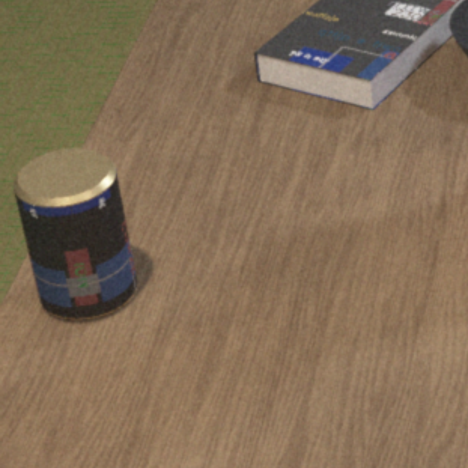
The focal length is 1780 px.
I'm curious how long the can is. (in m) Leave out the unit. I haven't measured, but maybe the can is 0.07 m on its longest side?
0.13
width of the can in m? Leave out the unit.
0.07
